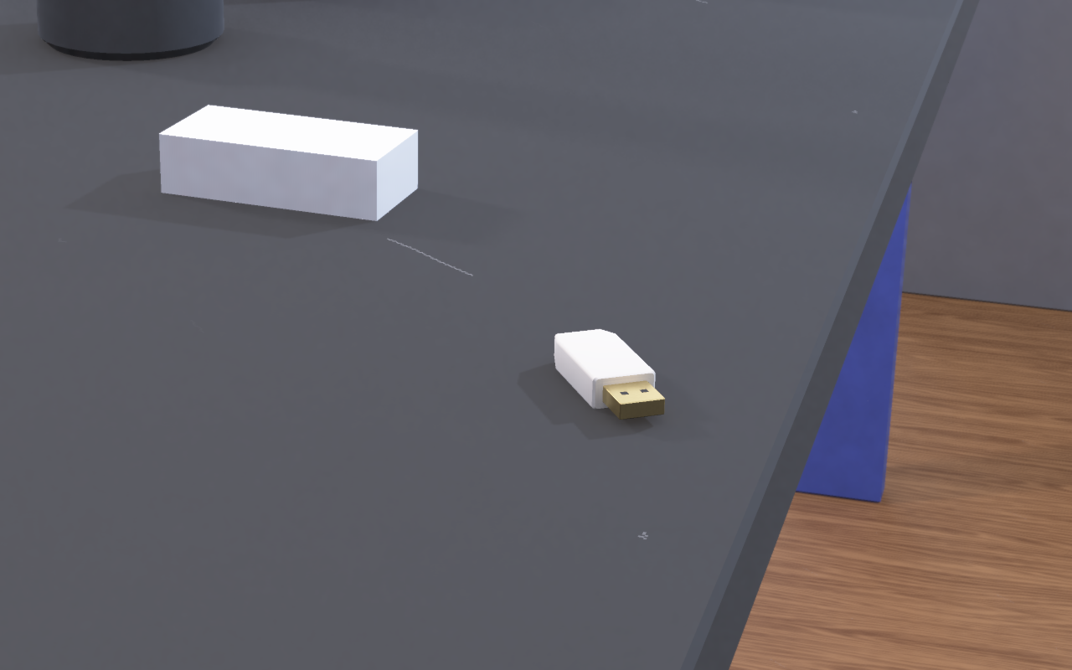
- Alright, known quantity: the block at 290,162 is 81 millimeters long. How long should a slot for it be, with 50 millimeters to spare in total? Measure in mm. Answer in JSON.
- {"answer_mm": 131}
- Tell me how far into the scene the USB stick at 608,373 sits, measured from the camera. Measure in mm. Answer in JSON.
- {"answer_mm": 569}
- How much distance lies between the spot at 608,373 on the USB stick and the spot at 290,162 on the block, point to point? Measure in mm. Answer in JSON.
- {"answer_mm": 175}
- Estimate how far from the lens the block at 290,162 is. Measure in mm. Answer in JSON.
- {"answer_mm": 703}
